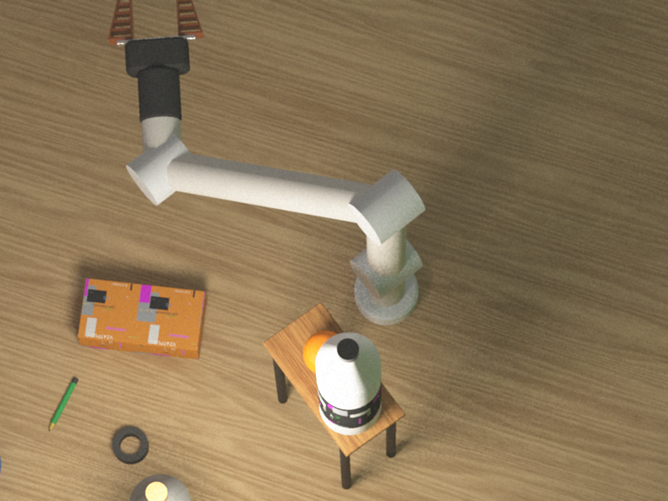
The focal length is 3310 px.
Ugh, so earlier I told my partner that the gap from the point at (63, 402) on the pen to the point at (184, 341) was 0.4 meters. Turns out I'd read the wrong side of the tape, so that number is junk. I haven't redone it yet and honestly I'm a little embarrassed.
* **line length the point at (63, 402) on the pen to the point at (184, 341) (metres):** 0.2
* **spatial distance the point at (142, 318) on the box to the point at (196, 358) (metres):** 0.1
